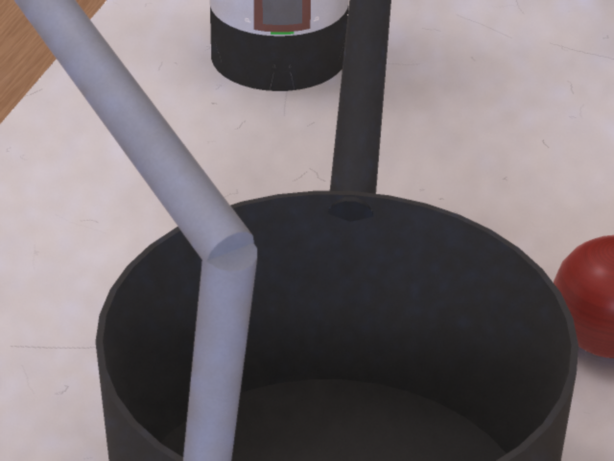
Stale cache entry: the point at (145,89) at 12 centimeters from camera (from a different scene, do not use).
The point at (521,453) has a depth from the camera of 65.9 centimeters.
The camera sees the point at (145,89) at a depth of 107.8 centimeters.
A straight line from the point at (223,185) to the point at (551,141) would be 20.2 centimeters long.
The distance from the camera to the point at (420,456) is 81.4 centimeters.
